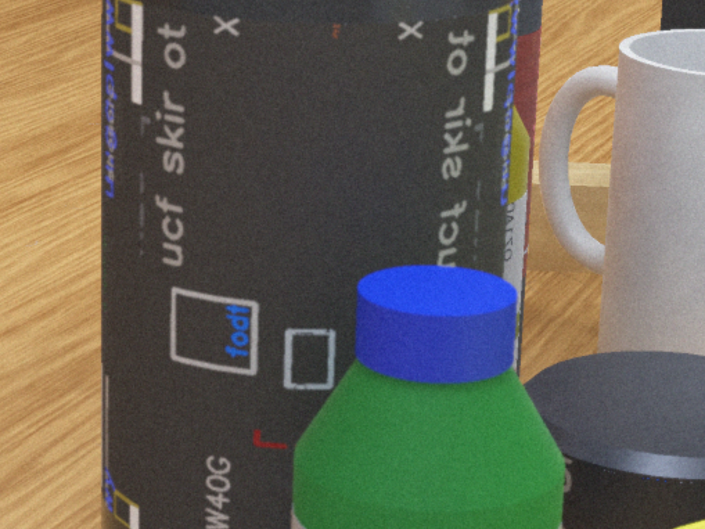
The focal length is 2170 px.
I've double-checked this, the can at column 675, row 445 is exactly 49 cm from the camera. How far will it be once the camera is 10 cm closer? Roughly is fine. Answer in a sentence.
That would be 39 cm.
